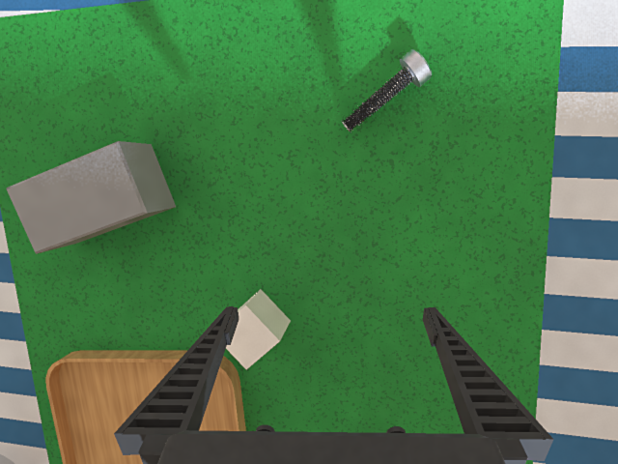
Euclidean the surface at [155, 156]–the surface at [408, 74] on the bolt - 16.9 cm
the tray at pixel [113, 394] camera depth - 28.8 cm
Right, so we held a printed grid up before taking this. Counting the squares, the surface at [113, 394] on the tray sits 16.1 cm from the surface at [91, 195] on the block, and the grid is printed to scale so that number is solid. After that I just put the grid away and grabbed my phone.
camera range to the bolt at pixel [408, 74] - 20.3 cm
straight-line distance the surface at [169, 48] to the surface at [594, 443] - 37.4 cm
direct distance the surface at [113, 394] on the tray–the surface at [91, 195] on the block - 16.1 cm
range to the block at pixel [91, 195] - 22.4 cm
